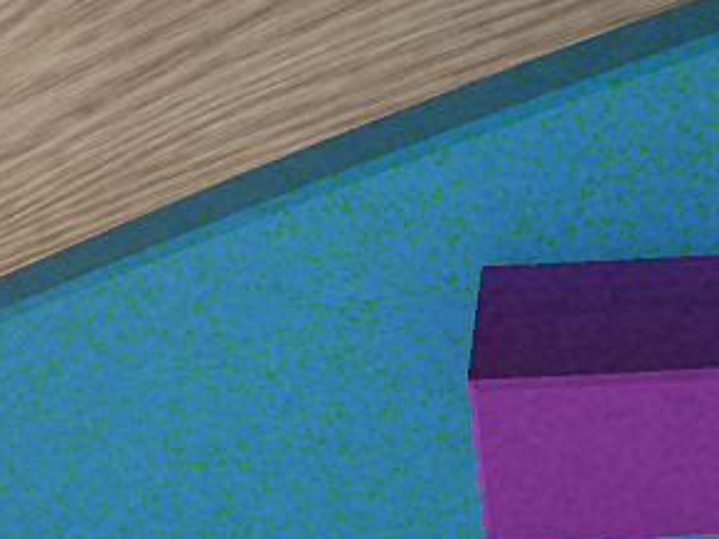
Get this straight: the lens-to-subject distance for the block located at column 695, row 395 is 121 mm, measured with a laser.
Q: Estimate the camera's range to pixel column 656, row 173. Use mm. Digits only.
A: 146
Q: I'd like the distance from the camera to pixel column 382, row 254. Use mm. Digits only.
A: 160
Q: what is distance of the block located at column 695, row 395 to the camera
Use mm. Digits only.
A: 121
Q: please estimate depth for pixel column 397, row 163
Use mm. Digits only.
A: 153
